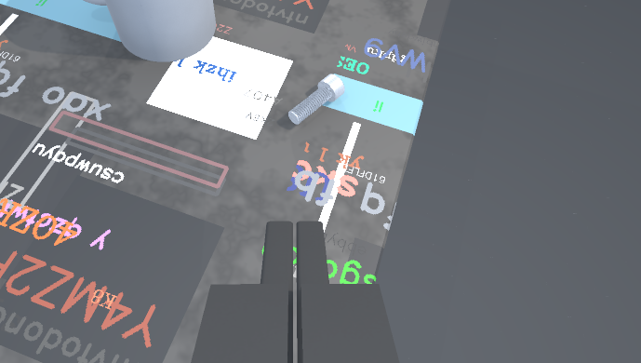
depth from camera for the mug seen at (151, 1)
29.9 cm.

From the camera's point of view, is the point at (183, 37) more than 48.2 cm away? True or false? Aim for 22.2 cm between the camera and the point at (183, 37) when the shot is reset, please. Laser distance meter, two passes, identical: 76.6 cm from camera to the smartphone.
False.

